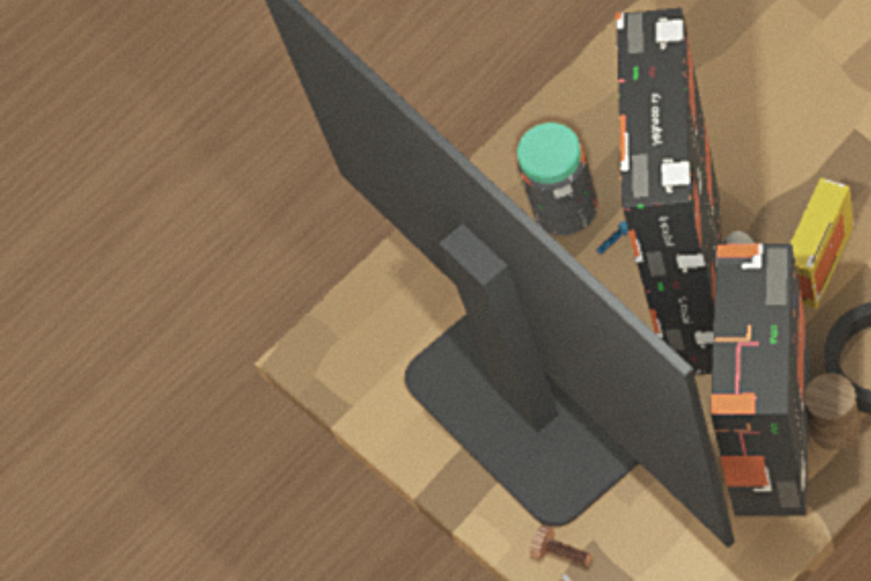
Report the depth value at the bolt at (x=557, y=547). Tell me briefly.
Around 233 cm.
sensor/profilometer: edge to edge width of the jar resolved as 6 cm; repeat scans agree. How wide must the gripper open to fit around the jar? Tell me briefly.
6 cm
